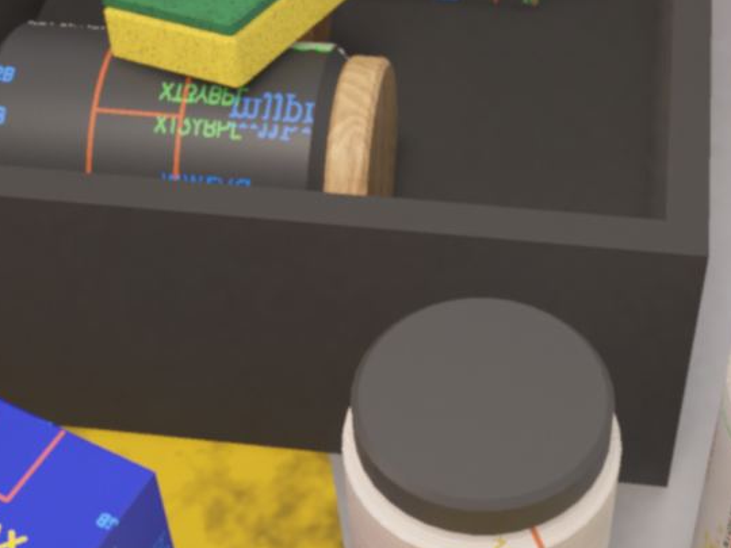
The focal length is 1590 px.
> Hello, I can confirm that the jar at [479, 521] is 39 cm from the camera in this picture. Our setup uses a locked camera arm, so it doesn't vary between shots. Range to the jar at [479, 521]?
39 cm
